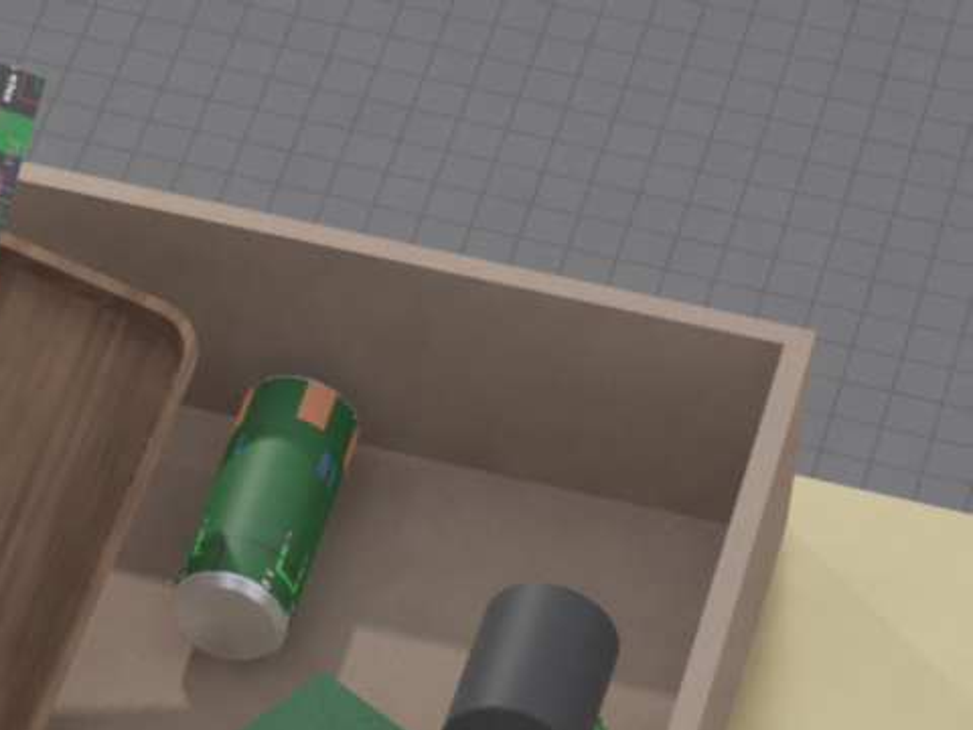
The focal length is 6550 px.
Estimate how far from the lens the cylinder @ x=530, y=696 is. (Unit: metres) Approximately 2.68 meters.
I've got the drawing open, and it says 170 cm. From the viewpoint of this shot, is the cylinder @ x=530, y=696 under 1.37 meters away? No.
